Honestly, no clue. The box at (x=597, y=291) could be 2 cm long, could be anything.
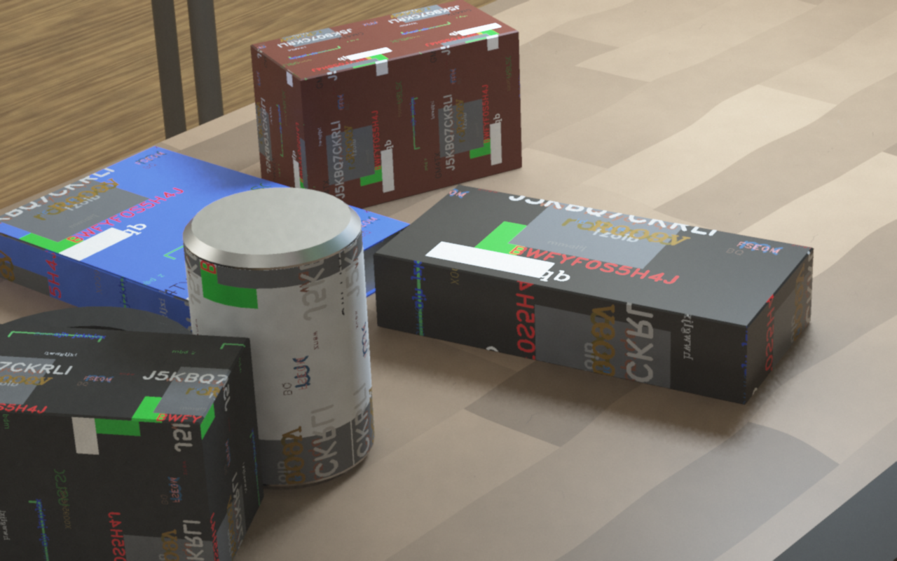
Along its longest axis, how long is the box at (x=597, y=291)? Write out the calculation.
Distance from the camera ≈ 100.1 cm
Edges: (373, 254), (802, 330)
Apparent size = √((802 - 373)² + (330 - 254)²) = 436 px
Focal length ≈ 2120 px
Physical size = distance from the camera · apparent size / focal length = 100.1 · 436 / 2120 = 20.6 cm
